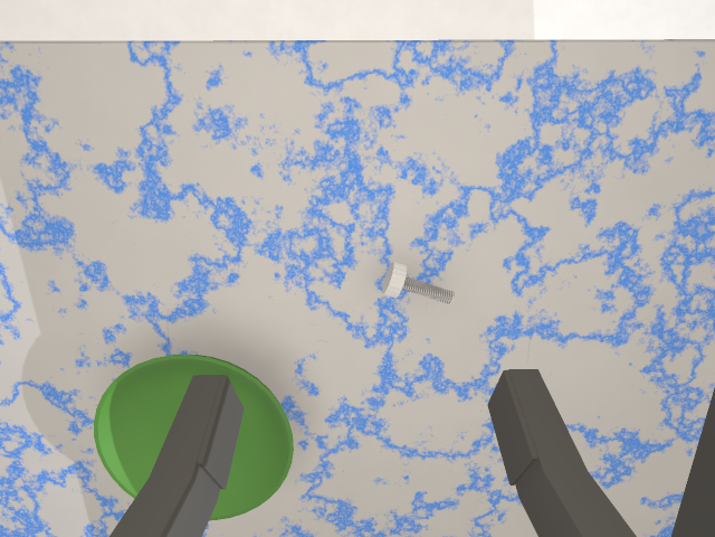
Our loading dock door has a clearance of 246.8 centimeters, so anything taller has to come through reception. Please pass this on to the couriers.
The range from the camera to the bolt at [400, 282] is 24.1 centimeters.
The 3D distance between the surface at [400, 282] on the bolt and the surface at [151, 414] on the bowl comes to 22.3 centimeters.
